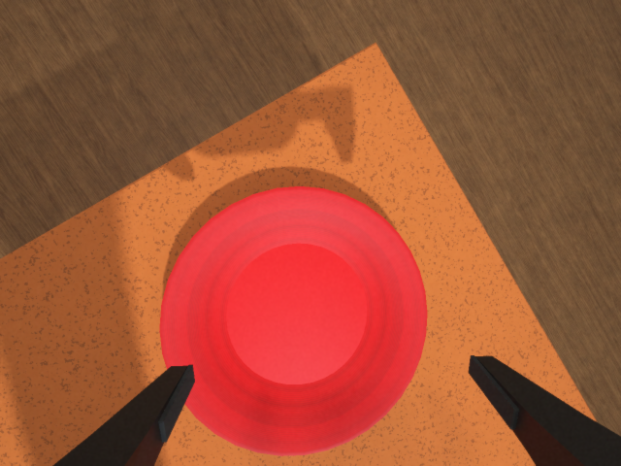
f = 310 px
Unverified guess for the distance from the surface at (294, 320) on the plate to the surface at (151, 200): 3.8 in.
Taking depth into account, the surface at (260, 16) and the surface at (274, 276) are 50.3 in apart.
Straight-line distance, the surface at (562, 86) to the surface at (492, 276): 63.5 in.
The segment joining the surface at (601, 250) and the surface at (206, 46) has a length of 74.4 in.
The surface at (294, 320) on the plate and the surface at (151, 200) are 5.7 in apart.
